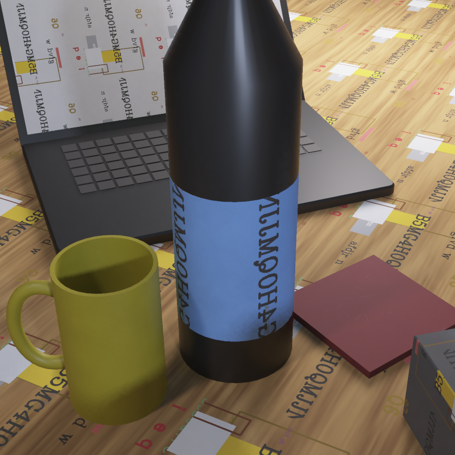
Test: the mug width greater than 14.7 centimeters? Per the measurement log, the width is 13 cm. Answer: No.
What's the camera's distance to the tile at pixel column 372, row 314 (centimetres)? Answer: Approx. 80.5 centimeters.
